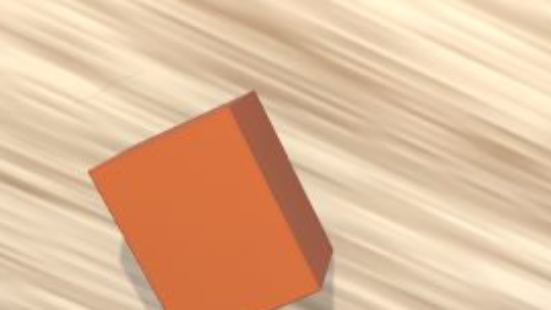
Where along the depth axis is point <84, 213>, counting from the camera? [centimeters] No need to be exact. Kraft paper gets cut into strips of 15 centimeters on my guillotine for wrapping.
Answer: 26
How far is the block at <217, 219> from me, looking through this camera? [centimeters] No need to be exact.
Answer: 22
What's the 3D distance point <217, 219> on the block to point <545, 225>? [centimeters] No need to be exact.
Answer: 10
